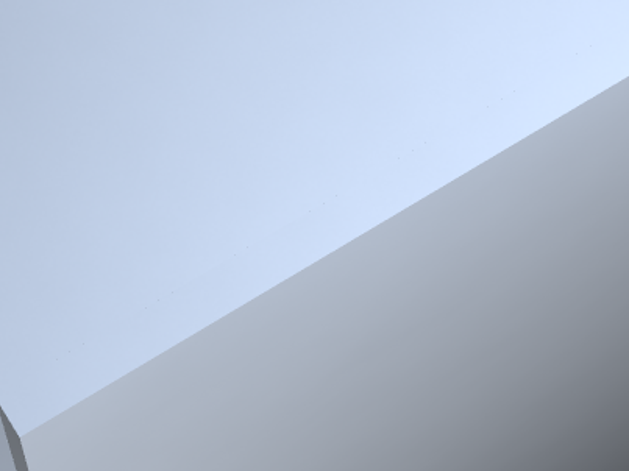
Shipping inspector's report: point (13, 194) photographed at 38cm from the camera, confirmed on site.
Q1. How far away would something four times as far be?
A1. 152cm

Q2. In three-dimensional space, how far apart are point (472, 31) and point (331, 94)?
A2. about 3cm

